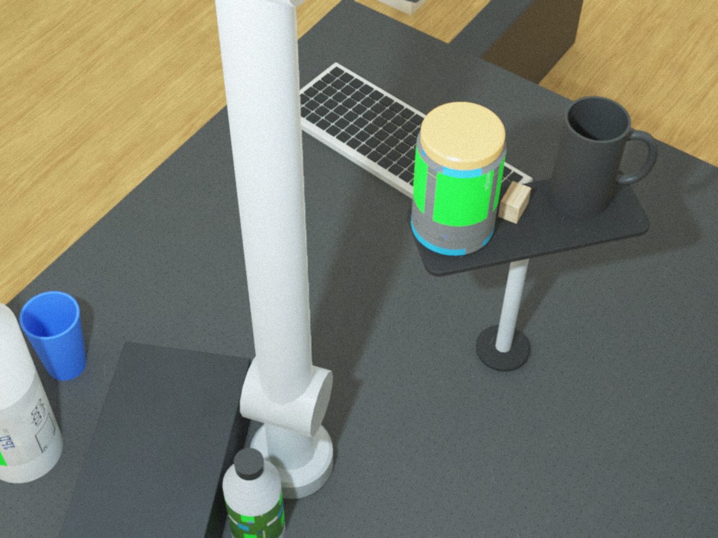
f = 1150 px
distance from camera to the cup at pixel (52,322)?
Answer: Roughly 53.9 inches.
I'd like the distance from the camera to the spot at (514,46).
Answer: Roughly 97.3 inches.
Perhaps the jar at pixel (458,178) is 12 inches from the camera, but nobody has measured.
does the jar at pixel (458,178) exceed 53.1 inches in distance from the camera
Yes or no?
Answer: No.
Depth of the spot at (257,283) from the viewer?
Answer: Roughly 39.7 inches.
